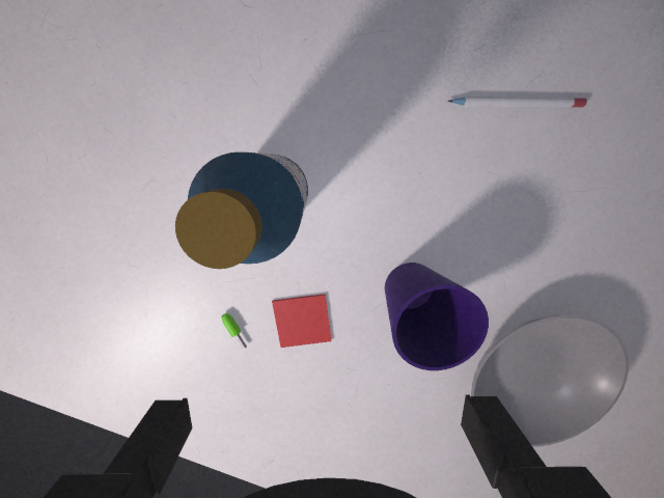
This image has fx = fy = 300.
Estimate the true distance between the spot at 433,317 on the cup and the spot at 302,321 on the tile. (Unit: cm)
12.4 centimeters
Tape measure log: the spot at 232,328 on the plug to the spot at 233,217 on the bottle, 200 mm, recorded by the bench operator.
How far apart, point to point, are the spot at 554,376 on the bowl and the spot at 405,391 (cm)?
16 centimeters
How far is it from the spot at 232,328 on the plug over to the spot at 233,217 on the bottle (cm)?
20 centimeters
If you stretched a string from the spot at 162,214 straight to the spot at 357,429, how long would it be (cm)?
29.9 centimeters
